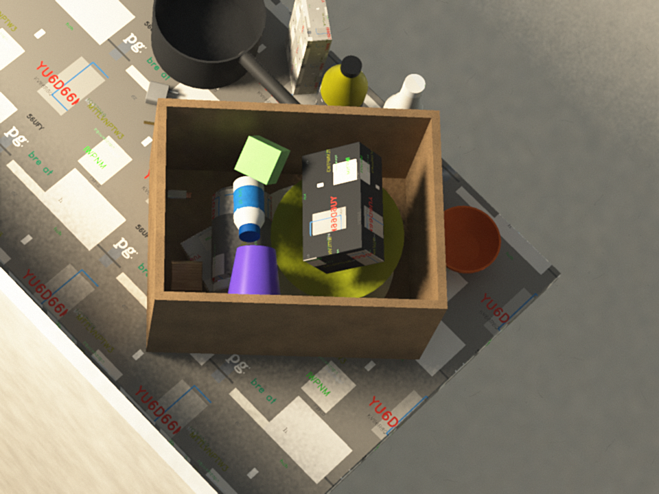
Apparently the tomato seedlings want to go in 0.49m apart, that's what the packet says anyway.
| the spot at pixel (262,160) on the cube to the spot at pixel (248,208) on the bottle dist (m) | 0.07 |
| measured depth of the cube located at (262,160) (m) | 2.86 |
